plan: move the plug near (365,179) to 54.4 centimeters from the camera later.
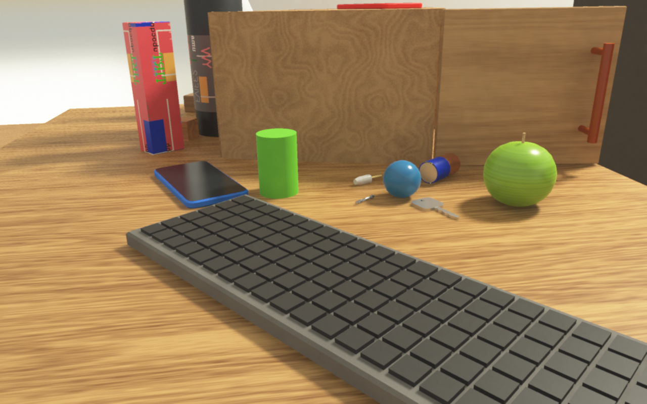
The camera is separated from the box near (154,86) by 69.8 centimeters.
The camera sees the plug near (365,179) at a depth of 58.7 centimeters.
